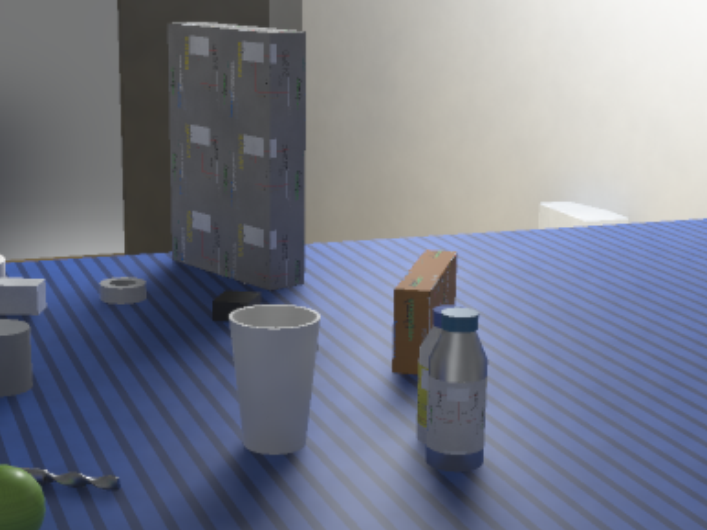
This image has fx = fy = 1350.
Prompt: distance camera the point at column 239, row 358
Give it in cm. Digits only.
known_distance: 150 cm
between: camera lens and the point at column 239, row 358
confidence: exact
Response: 150

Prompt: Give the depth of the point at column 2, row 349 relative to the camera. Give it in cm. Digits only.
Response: 168.2

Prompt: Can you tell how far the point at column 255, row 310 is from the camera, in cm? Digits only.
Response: 155.7

